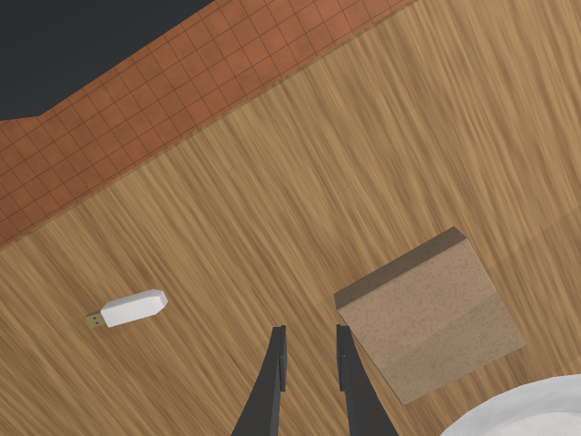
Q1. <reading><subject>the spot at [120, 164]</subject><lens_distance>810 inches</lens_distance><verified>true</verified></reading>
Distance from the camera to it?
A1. Roughly 43 inches. The 810 inches figure must have the wrong number or unit.

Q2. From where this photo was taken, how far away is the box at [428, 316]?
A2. 9.3 inches

